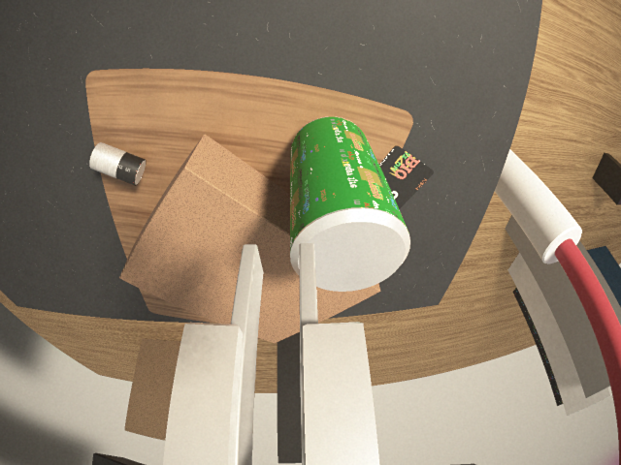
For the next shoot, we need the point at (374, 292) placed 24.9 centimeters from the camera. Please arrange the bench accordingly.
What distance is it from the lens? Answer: About 29.5 centimeters from the camera.
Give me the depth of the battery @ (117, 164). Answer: Looks like 19.9 centimeters.
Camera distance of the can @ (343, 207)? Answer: I'd say 12.8 centimeters.
